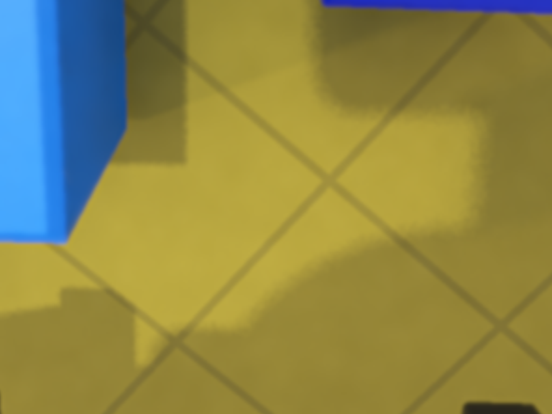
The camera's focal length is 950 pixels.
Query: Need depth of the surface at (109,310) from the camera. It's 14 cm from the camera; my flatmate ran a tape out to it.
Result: 14 cm
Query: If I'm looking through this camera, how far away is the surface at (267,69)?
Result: around 12.8 cm
